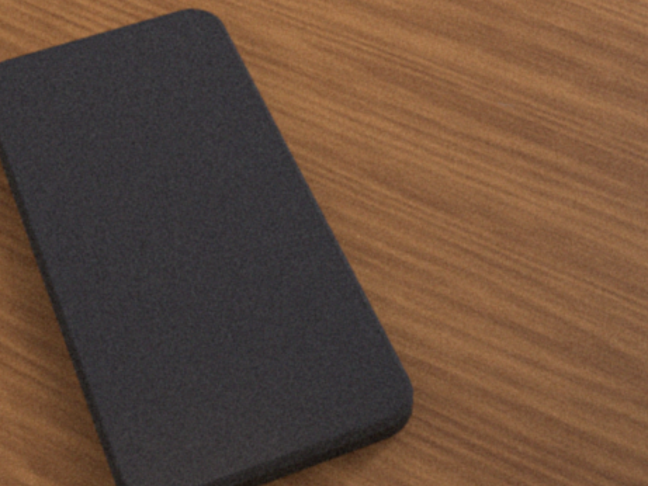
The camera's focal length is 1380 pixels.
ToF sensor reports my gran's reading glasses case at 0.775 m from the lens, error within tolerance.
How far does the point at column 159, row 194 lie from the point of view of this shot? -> 0.366 m.
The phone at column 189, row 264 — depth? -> 0.352 m.
